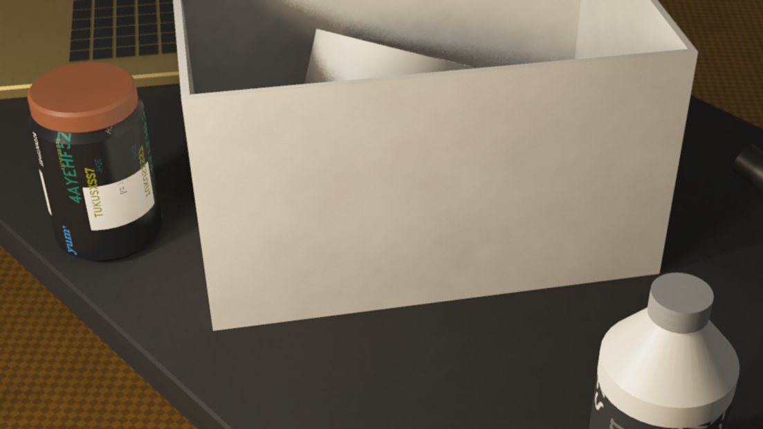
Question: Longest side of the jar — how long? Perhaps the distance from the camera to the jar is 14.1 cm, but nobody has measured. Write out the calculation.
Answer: Depth ≈ 77.8 cm
Edge pixels: (74, 64), (119, 258)
Span in pixels = √((119 - 74)² + (258 - 64)²) = 199 px
Focal length ≈ 1180 px
True span = depth × span in pixels / focal length = 77.8 × 199 / 1180 = 13.1 cm
